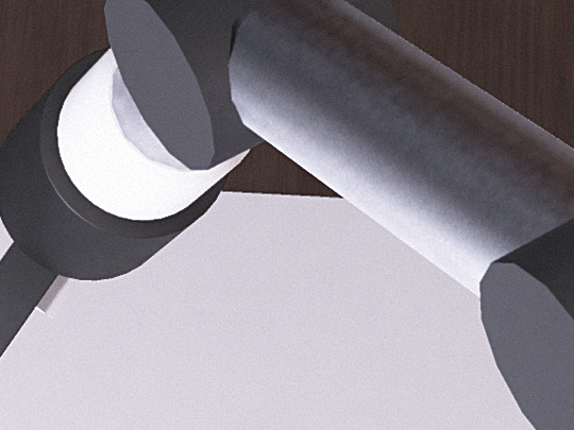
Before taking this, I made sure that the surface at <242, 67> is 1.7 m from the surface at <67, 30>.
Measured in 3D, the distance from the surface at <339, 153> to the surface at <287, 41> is 0.05 m.
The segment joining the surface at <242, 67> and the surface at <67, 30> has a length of 1.7 m.
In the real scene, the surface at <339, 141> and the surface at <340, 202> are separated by 0.73 m, point to point.
